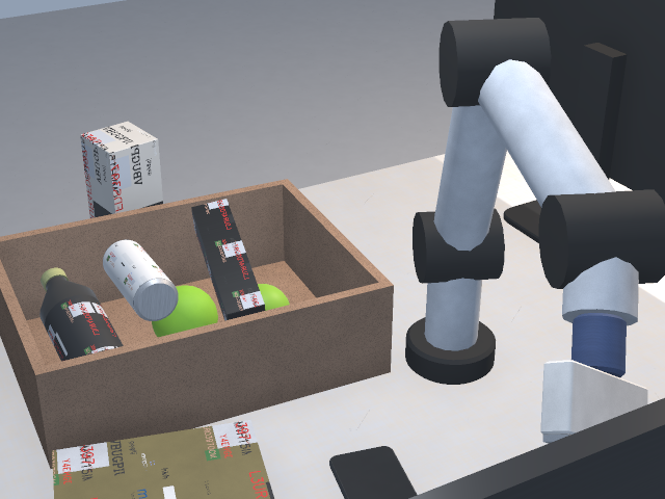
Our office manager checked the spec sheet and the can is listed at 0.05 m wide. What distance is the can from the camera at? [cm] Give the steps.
True span: about 5.0 cm (given)
Edges: (121, 293), (158, 266)
Apparent span = sqrt((158 - 121)^2 + (293 - 266)^2) = 46 px
Focal length: about 1100 px
Distance = focal length * true span / apparent span = 1100 * 5.0 / 46 = 119.6 cm
